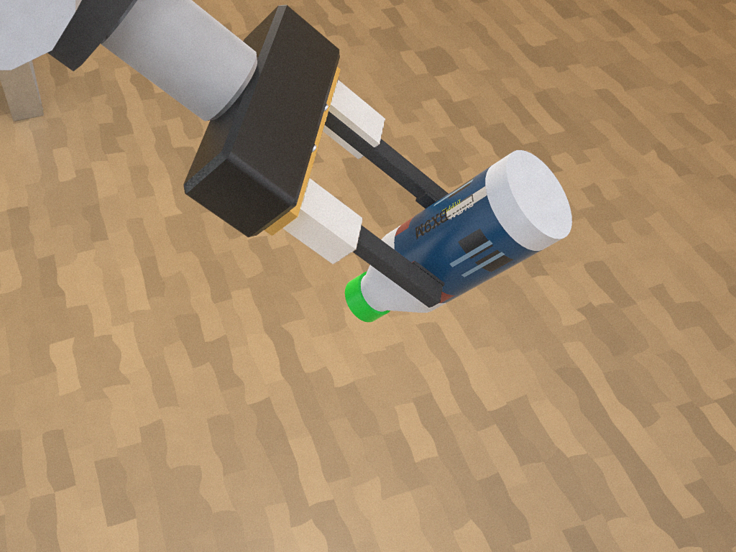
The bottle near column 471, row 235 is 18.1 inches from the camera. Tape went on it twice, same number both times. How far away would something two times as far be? 36.2 inches.
